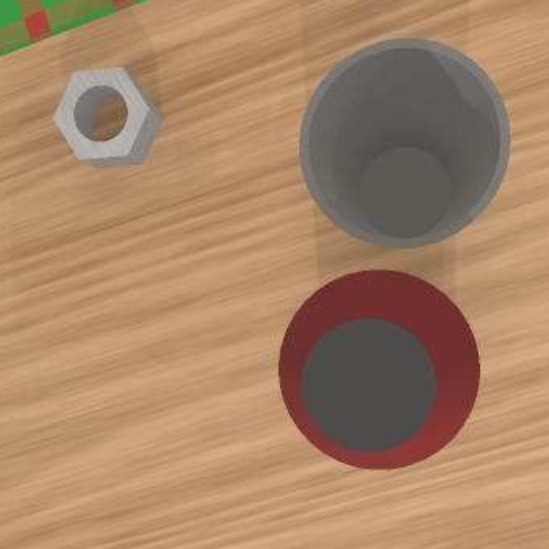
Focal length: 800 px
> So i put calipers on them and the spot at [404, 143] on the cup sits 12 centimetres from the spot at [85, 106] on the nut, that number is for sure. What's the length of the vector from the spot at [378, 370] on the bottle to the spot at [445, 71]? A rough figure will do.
11 centimetres
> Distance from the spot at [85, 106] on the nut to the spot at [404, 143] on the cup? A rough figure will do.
12 centimetres
